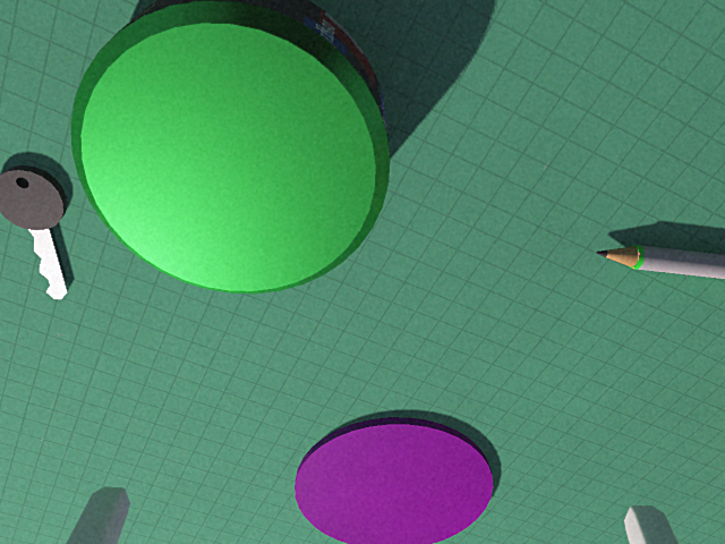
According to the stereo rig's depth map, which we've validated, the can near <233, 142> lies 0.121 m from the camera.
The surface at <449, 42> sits 0.136 m from the camera.
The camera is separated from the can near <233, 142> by 0.121 m.
